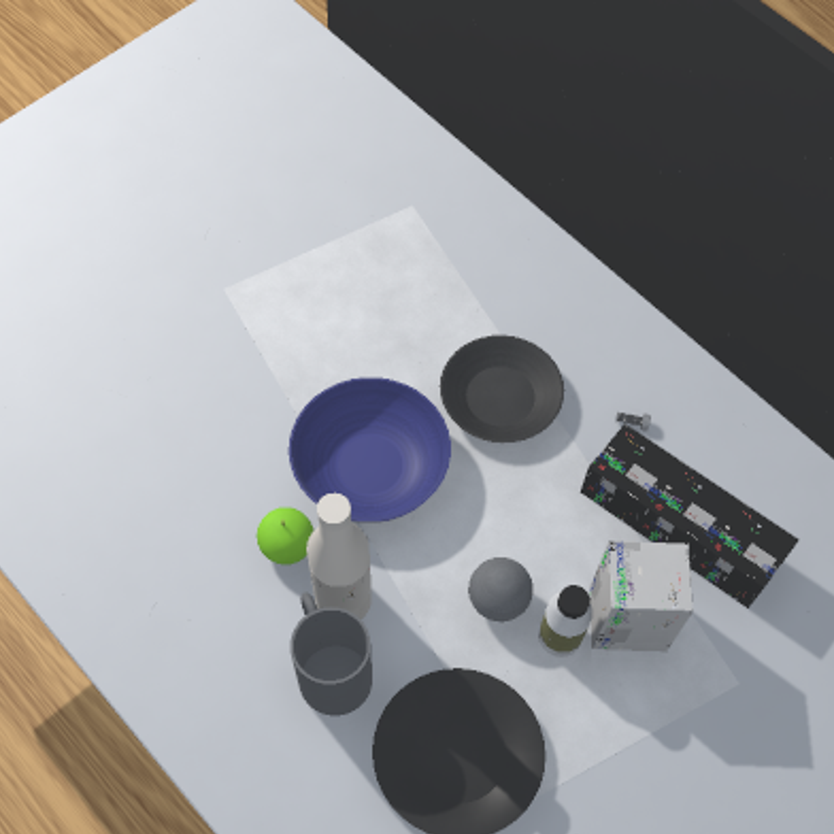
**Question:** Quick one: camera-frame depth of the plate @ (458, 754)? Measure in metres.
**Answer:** 1.211

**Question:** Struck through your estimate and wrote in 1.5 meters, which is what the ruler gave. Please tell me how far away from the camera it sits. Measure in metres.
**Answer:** 1.5

